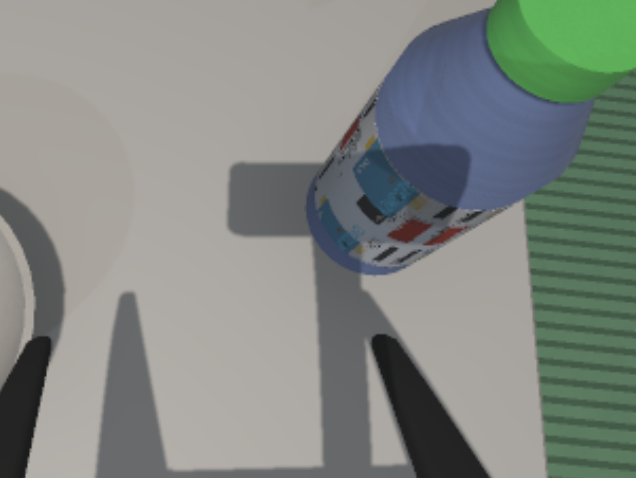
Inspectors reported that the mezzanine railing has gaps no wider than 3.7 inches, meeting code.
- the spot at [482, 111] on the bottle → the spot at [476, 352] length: 5.2 inches.
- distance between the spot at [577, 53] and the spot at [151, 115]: 6.7 inches.
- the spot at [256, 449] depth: 9.4 inches.
